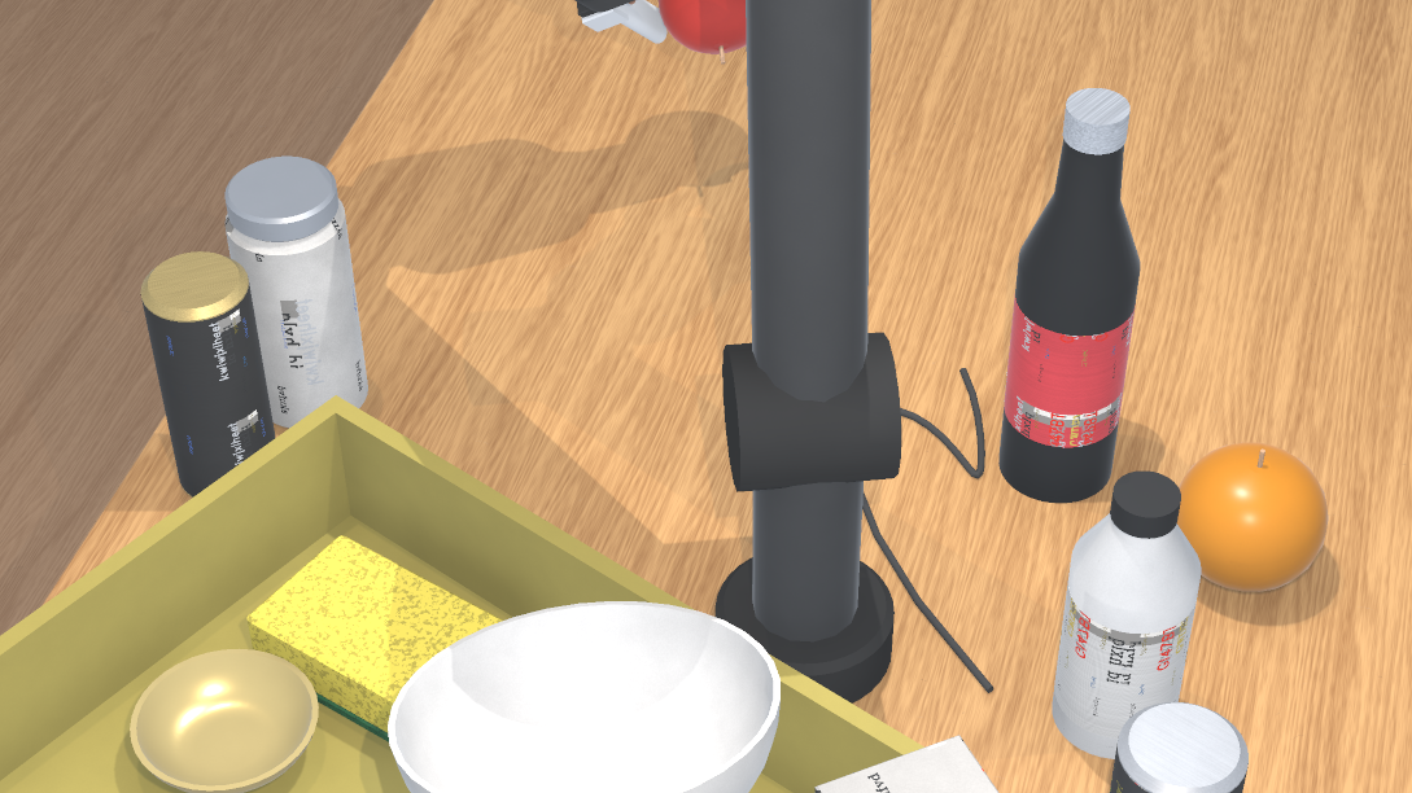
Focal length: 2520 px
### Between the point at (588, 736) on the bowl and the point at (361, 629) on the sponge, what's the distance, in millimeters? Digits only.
140

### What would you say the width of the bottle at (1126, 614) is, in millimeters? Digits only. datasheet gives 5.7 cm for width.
57

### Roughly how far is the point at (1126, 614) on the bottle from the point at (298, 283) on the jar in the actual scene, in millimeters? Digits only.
454

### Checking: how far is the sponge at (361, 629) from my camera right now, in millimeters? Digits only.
1197

